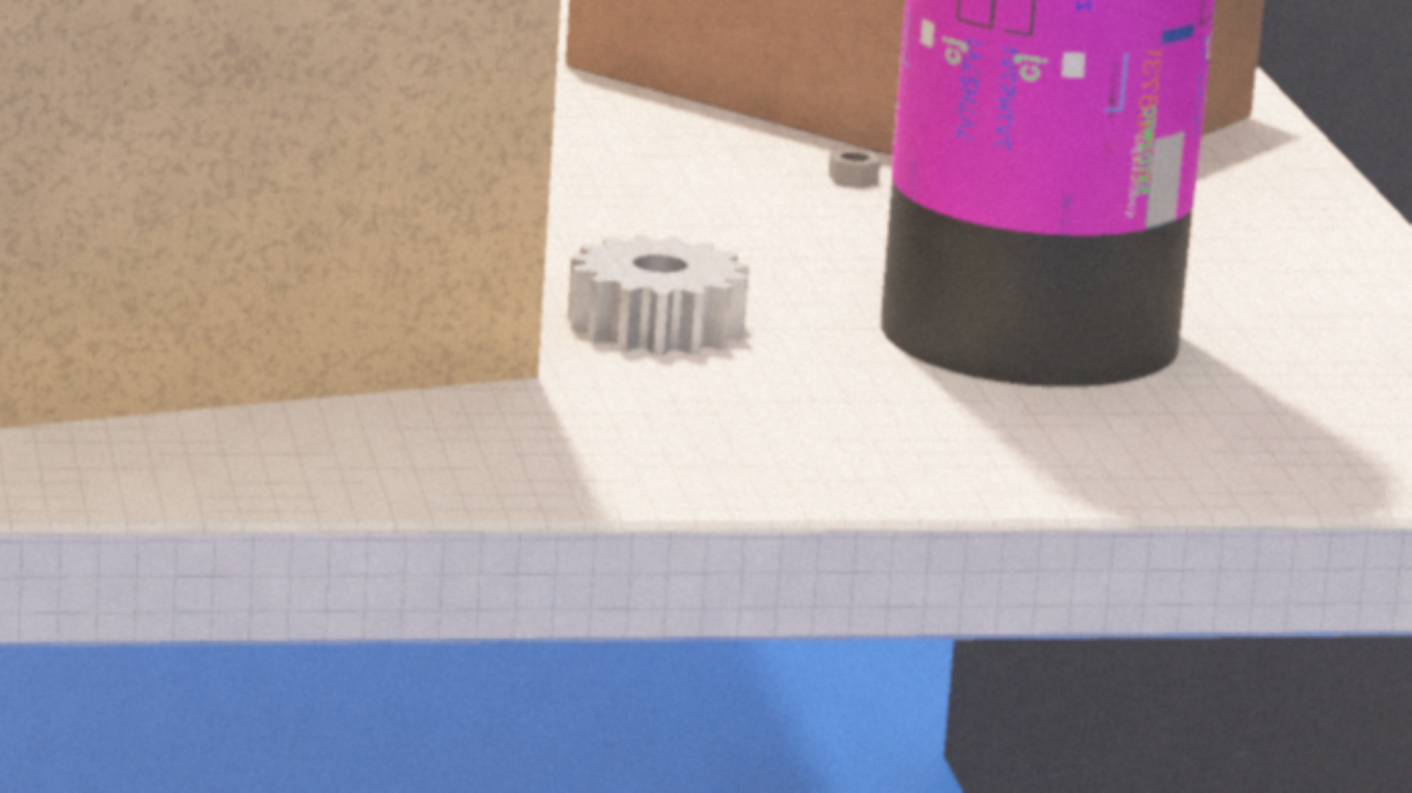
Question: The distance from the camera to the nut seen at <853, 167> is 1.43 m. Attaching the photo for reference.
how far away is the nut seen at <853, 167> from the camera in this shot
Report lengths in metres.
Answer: 1.43 m

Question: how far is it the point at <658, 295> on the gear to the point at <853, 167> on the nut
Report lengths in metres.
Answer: 0.15 m

